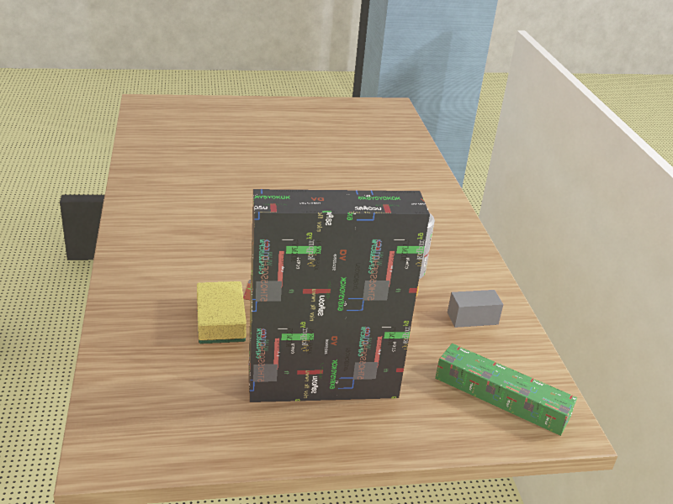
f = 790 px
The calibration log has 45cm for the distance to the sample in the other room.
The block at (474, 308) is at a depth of 122cm.
